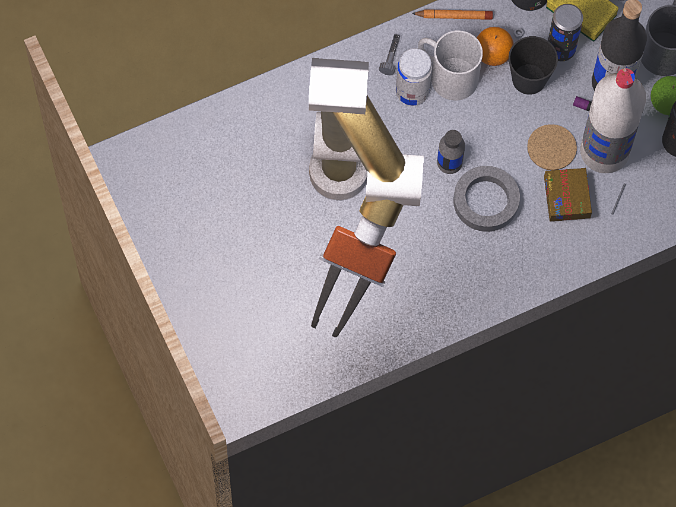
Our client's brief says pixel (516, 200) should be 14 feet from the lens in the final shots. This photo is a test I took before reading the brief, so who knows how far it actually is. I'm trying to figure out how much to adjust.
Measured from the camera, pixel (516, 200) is 14.5 feet away.
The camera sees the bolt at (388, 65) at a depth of 14.8 feet.
